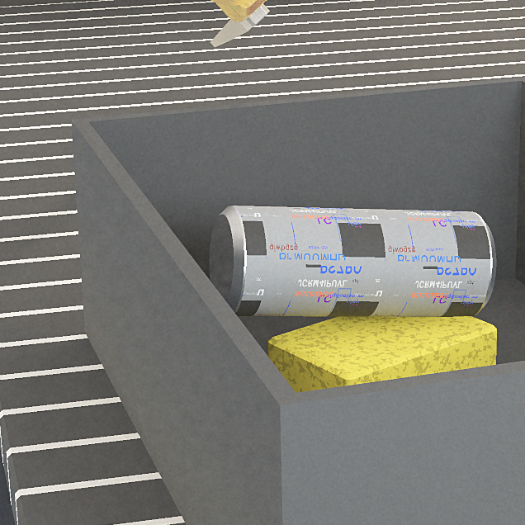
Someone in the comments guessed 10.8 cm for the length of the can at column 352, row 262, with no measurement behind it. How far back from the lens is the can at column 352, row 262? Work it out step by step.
True size: about 14.0 cm
Edges: (209, 260), (495, 262)
Apparent size = sqrt((495 - 209)^2 + (262 - 260)^2) = 286 px
Focal length: about 1730 px
Depth = focal length * true size / apparent size = 1730 * 14.0 / 286 = 84.7 cm
